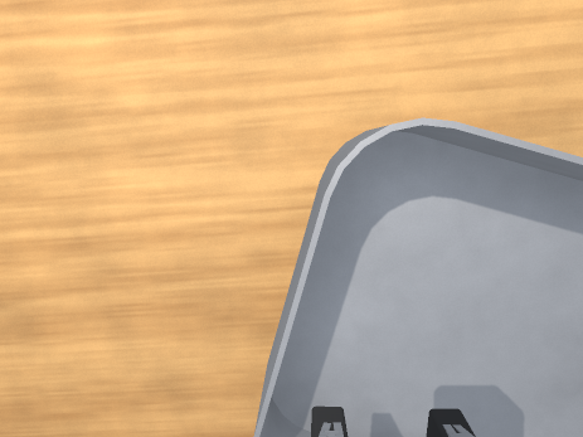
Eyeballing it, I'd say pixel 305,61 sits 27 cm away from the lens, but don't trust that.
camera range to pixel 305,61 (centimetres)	21.3
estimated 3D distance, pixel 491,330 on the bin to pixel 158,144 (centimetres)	21.6
